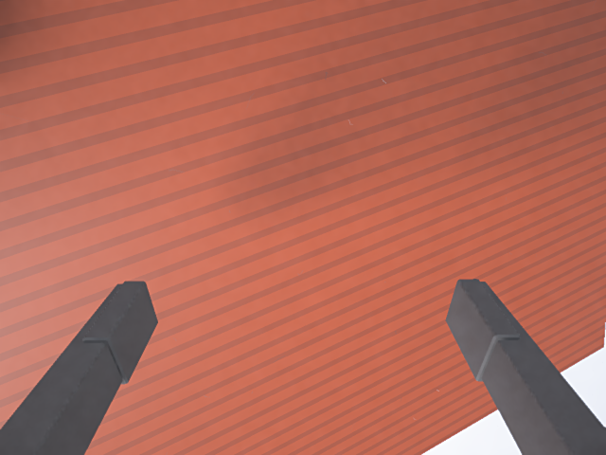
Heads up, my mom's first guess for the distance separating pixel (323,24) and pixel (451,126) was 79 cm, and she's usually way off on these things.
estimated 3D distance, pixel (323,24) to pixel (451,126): 9 cm
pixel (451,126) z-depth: 19 cm
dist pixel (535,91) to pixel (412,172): 9 cm
